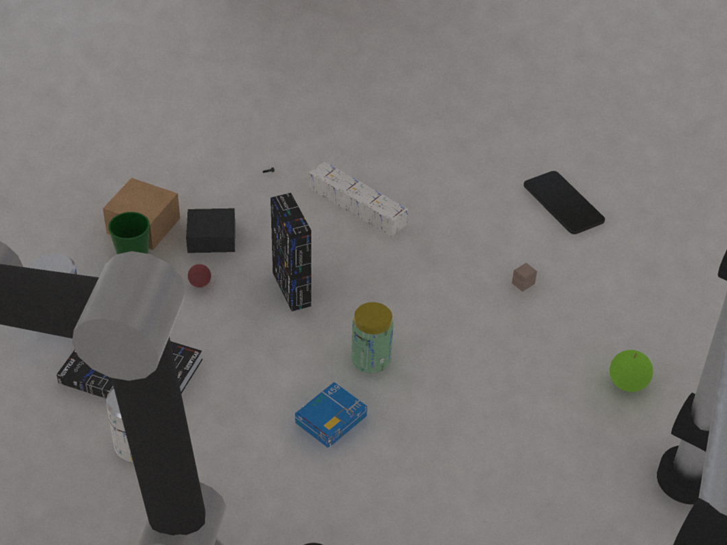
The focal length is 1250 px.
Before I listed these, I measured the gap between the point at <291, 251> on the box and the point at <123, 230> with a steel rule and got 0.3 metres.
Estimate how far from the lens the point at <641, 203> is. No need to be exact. ~2.1 metres
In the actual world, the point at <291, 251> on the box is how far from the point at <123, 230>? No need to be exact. 0.3 metres
